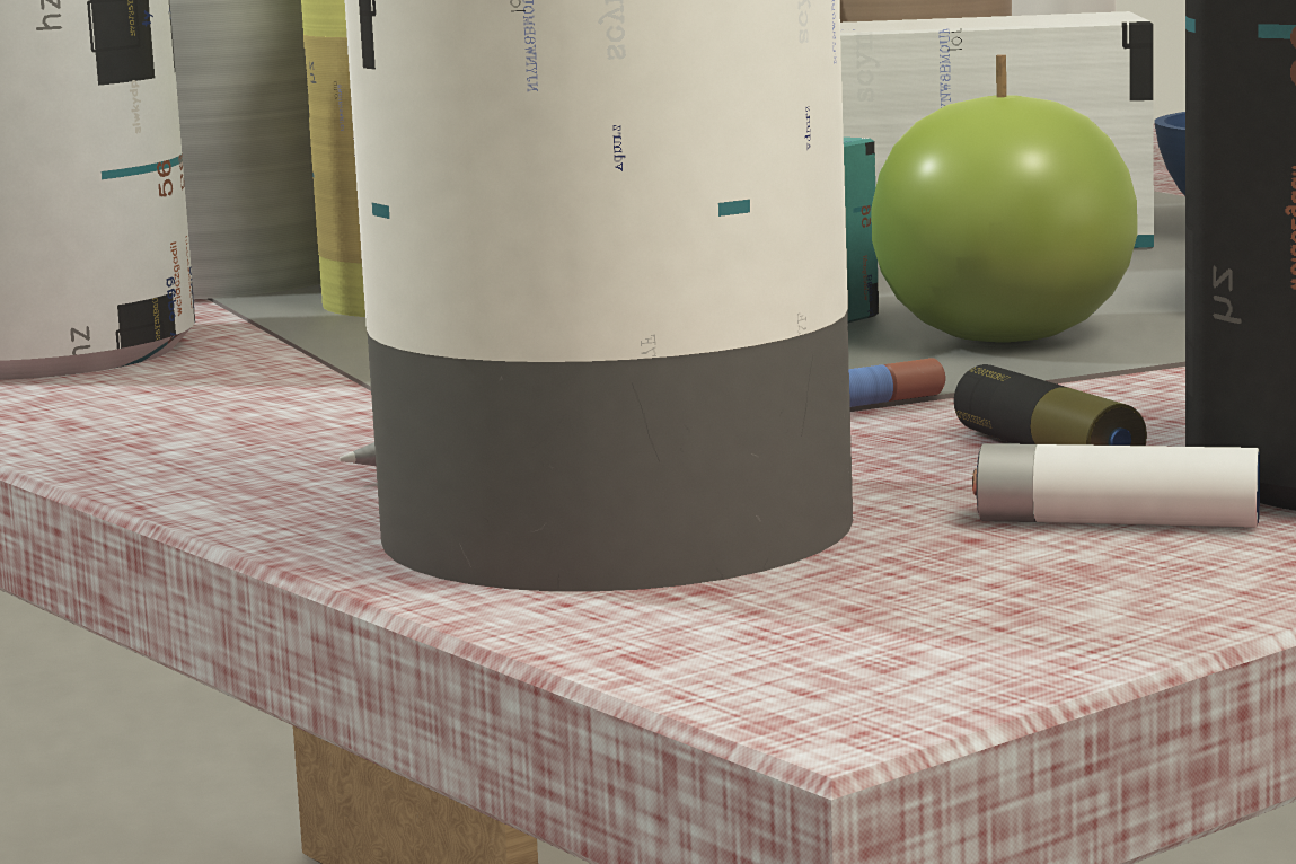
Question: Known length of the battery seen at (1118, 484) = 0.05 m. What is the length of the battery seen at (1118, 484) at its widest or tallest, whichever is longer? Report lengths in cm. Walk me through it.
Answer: True size ≈ 5.0 cm (your figure)
Answer: 5.0 cm
